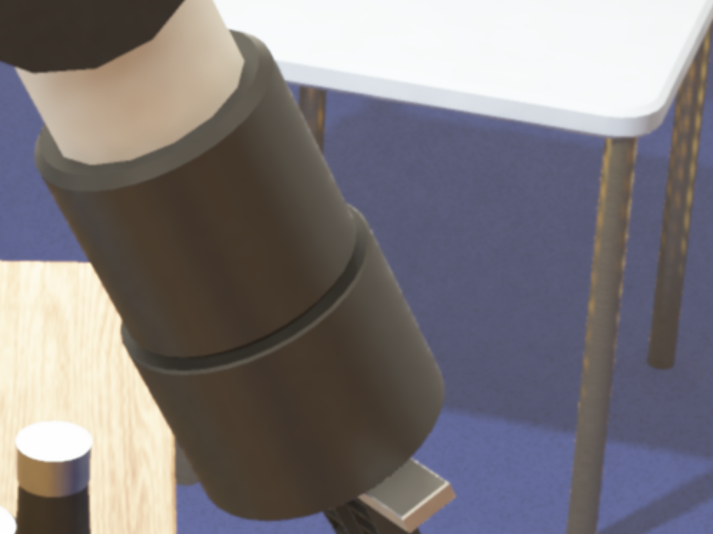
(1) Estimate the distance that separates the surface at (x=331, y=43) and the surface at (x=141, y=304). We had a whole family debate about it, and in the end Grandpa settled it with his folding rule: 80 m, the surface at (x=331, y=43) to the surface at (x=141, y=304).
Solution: Roughly 80.3 inches. The 80 m figure must have the wrong number or unit.
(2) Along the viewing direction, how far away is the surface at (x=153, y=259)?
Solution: 34.8 inches
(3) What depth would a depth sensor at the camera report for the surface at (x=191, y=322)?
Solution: 35.2 inches
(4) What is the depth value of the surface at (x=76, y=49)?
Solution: 33 inches
